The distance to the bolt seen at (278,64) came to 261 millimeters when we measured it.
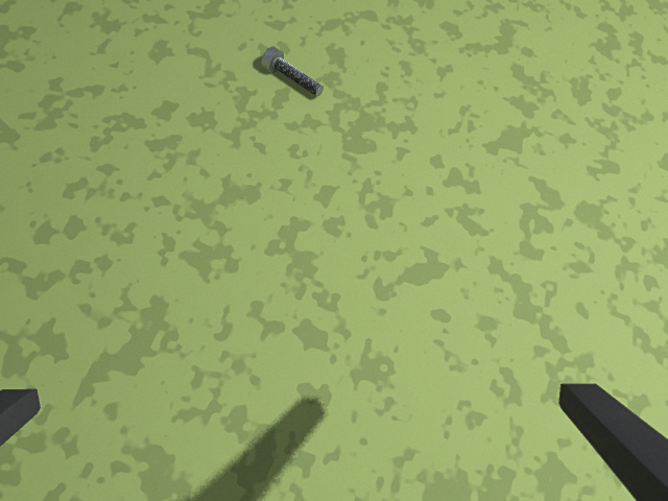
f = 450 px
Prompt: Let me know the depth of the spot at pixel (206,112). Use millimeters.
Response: 255 millimeters.

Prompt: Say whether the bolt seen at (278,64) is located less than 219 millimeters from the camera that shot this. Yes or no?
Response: no

